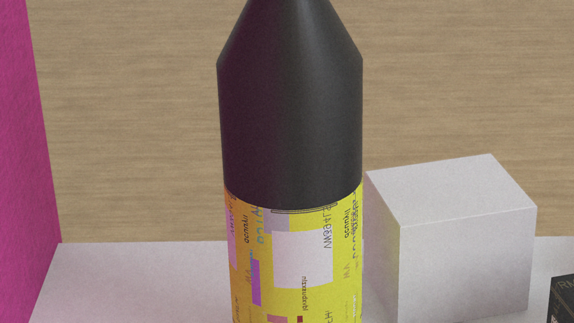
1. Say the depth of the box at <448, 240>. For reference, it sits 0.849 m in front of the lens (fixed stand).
0.849 m
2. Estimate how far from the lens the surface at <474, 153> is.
approx. 2.568 m
